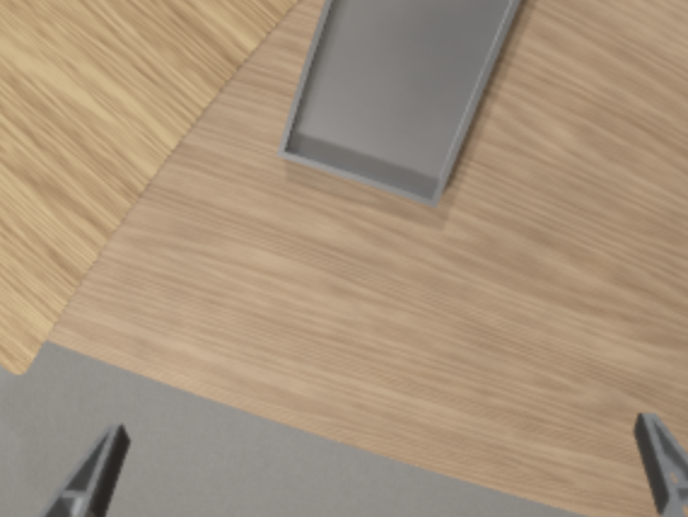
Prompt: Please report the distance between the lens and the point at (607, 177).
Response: 372 millimetres

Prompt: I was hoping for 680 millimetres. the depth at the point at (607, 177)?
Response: 372 millimetres

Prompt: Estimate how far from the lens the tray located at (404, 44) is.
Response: 356 millimetres

